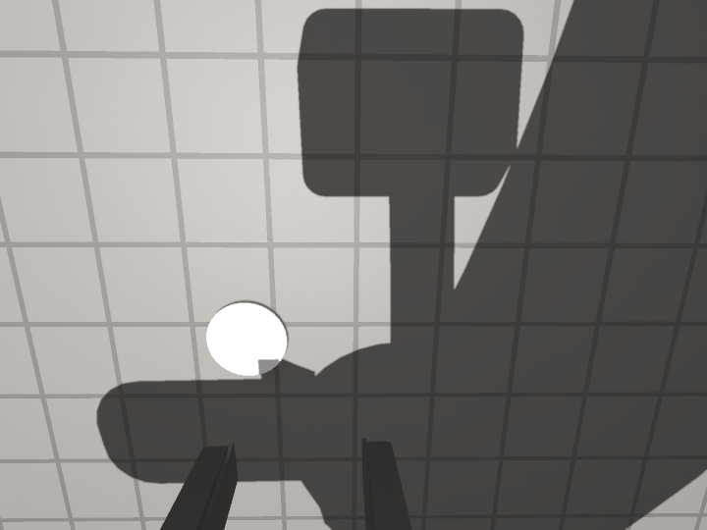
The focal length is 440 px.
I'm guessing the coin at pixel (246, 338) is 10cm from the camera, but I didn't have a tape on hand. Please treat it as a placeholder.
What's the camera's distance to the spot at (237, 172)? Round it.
~12cm.
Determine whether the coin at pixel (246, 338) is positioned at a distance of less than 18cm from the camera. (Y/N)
Y.
